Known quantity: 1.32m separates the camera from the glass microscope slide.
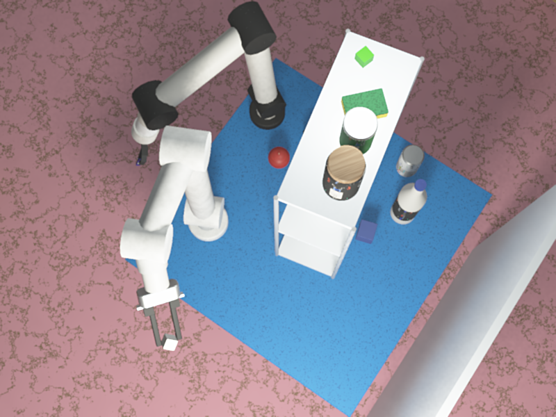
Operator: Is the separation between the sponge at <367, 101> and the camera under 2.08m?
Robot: yes
